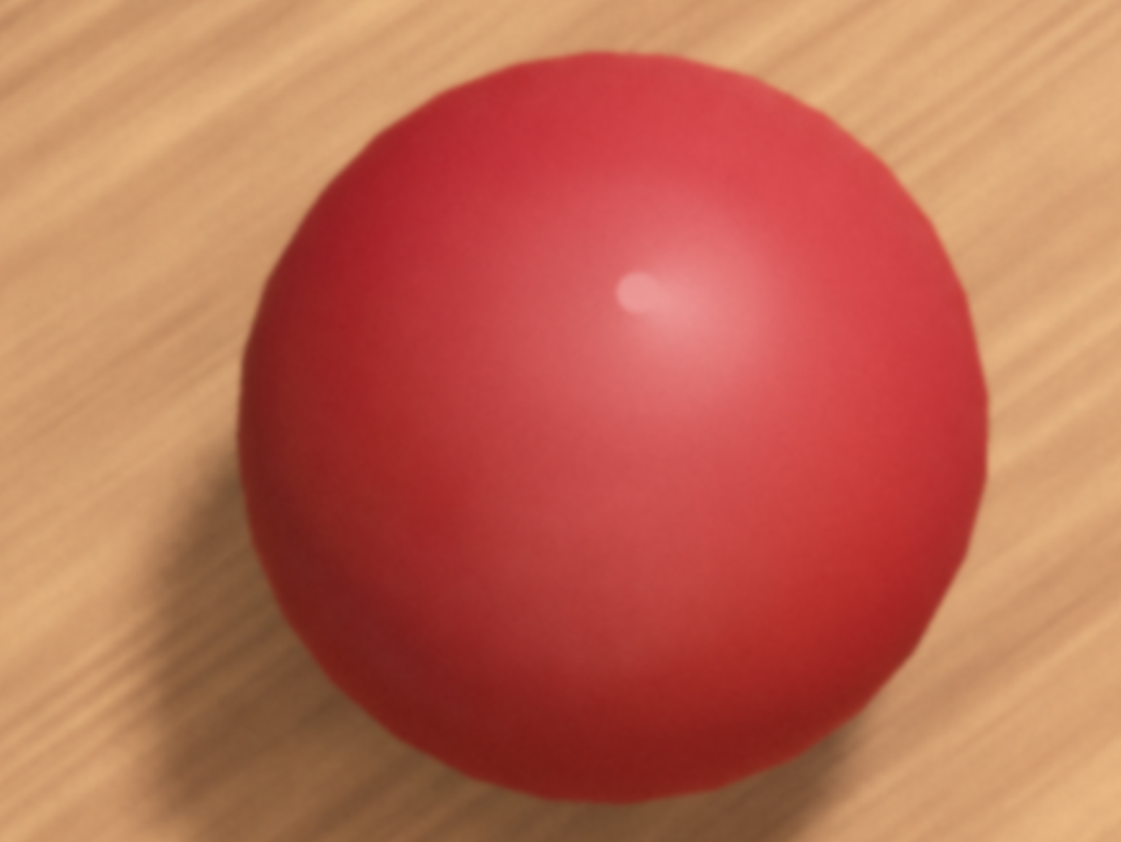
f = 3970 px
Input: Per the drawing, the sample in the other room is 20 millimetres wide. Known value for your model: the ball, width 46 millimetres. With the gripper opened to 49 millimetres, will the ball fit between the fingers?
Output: yes
